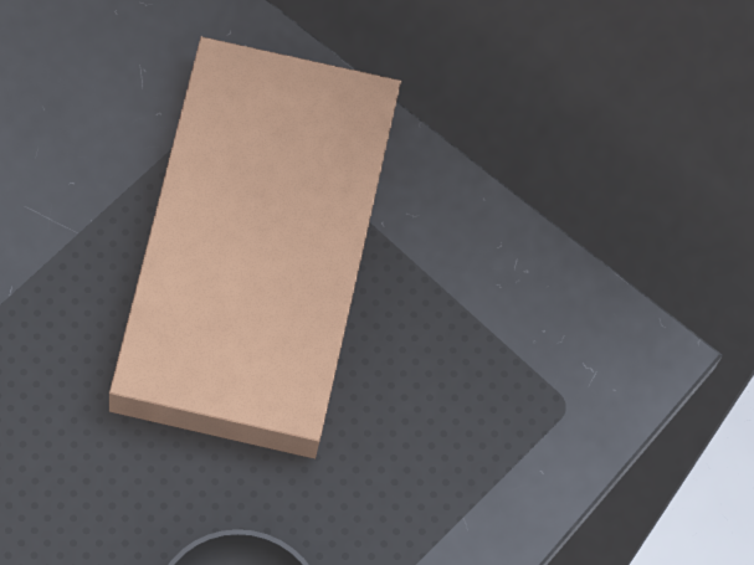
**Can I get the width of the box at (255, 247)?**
~0.13 m.

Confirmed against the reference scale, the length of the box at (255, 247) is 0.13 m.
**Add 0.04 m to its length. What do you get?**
0.17 m.

